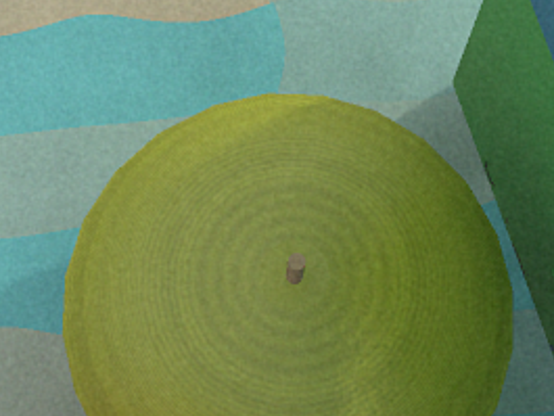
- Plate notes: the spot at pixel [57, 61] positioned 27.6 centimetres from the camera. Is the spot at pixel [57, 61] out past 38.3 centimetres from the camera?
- No.
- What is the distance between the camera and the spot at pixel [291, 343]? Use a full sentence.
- Along the camera's viewing axis, the spot at pixel [291, 343] is 22.1 centimetres out.
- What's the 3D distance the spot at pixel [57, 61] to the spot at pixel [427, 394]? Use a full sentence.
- Measured point to point, the spot at pixel [57, 61] and the spot at pixel [427, 394] are 7.8 centimetres apart.
